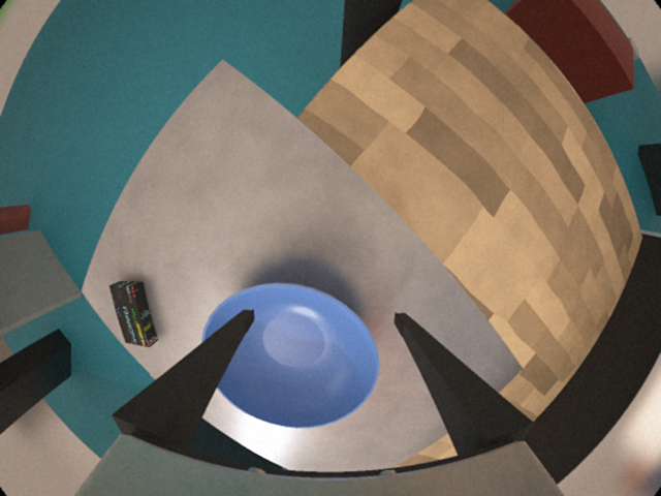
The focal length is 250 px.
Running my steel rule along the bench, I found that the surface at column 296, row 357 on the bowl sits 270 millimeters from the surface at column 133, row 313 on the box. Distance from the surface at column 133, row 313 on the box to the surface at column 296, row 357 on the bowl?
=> 270 millimeters
